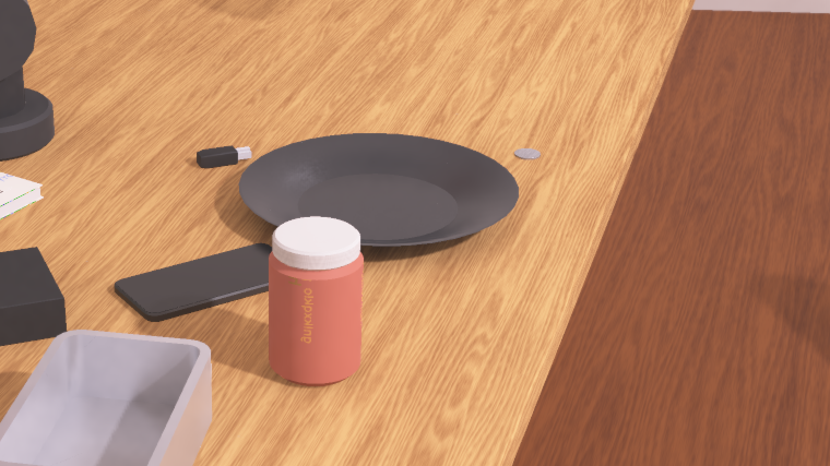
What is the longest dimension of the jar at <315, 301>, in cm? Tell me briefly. About 12cm, I think.
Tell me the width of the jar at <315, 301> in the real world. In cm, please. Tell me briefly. roughly 7cm
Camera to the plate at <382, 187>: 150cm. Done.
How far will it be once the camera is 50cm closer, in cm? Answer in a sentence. That would be 100cm.
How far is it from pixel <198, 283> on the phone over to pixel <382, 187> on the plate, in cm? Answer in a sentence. I get 26cm.
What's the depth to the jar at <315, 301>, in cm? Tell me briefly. 116cm from the camera.
